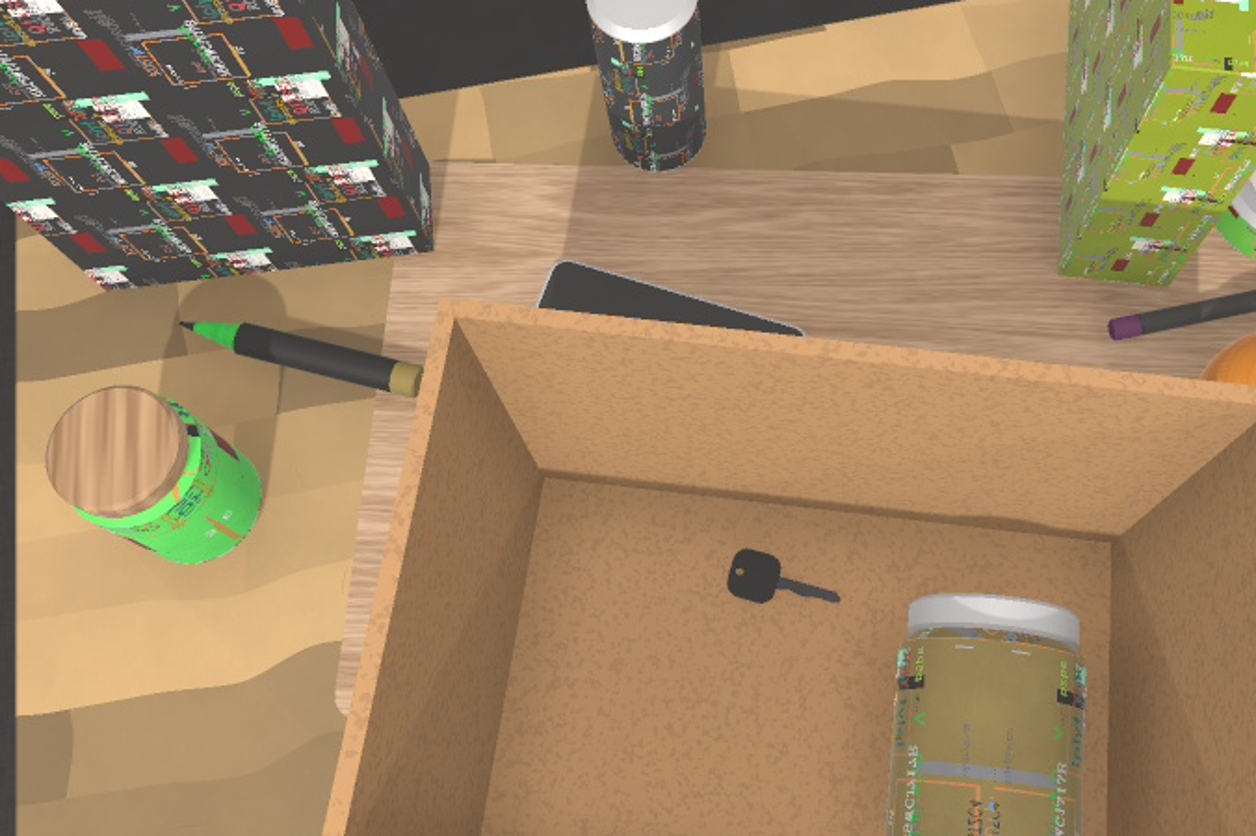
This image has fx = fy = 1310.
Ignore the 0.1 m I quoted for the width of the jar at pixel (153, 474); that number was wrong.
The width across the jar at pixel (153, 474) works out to 0.061 m.
